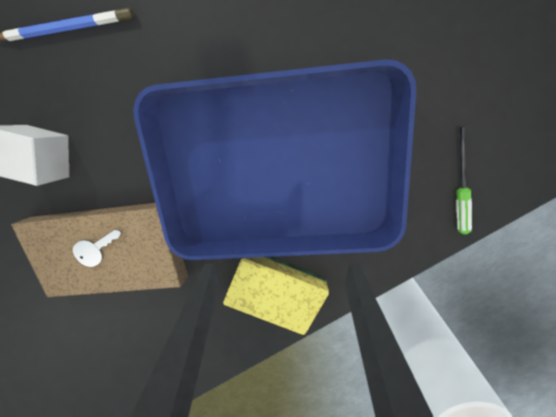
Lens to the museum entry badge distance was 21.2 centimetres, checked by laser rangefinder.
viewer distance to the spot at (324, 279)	27.1 centimetres
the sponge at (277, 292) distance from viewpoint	25.5 centimetres
